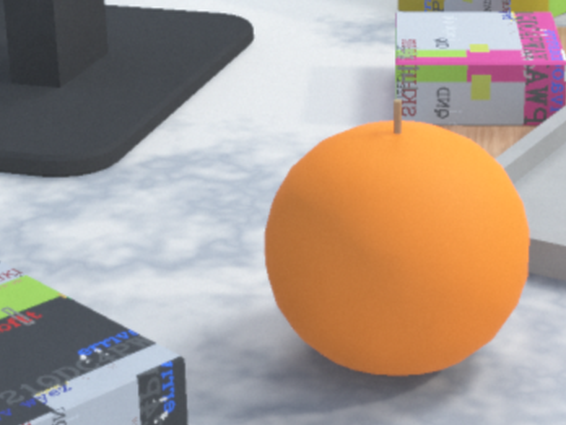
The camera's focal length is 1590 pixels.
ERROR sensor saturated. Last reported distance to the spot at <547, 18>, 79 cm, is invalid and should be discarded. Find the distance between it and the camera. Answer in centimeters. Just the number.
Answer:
75
